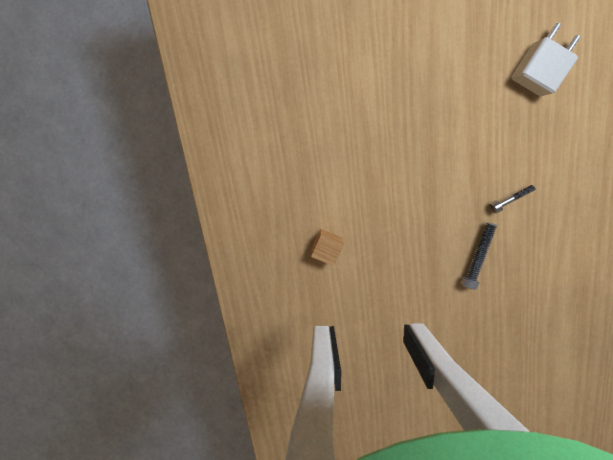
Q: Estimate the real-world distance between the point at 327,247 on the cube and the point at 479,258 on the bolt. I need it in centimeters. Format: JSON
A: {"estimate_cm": 14.5}
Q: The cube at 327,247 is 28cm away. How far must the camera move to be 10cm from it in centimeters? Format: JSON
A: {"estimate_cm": 18}
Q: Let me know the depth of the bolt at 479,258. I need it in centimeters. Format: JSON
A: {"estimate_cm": 29.1}
